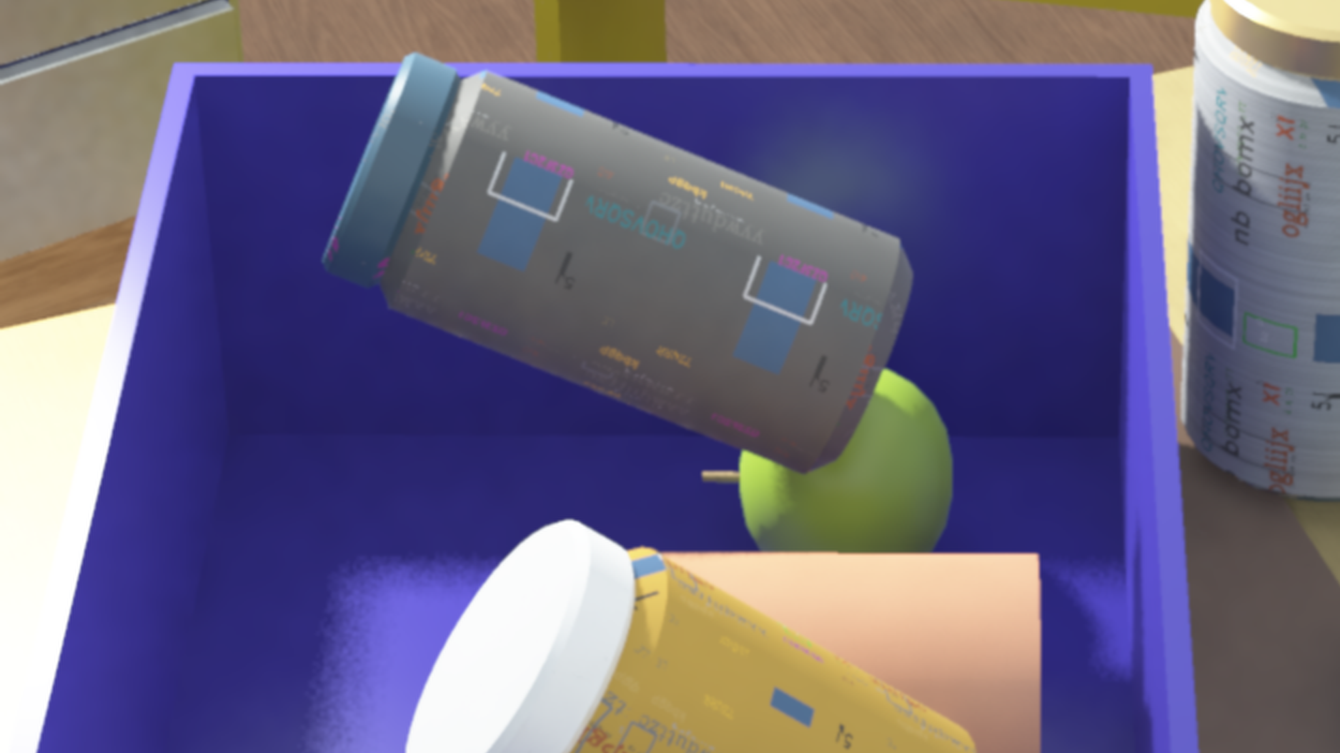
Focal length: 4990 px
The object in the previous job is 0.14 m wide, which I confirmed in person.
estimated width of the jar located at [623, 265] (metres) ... 0.06
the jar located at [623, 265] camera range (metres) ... 1.23
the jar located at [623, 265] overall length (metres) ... 0.14
